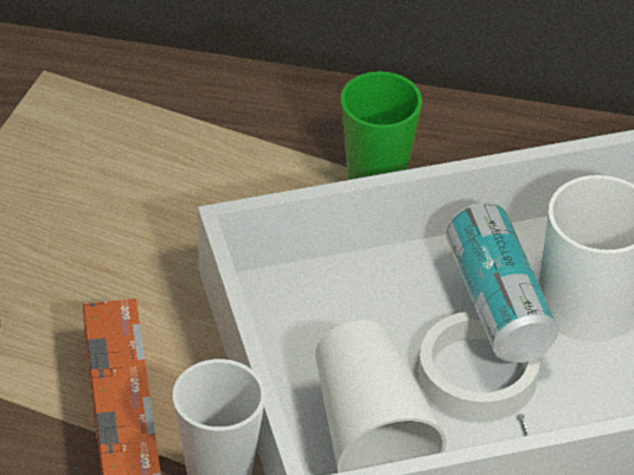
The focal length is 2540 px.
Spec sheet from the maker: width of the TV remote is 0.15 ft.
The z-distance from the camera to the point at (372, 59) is 8.4 ft.
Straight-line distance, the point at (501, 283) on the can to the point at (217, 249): 0.7 ft.
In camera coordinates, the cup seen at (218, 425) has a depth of 6.3 ft.
